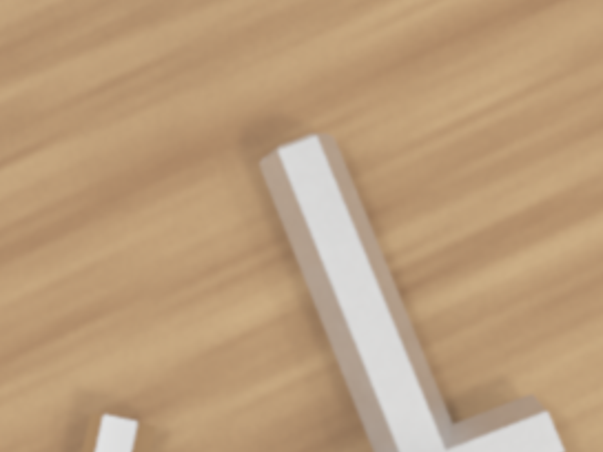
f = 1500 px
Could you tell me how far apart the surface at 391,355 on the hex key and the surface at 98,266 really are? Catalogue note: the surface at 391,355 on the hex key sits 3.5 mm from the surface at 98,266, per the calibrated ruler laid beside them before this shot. 3.5 mm can't be right. It looks like about 3.5 centimeters.
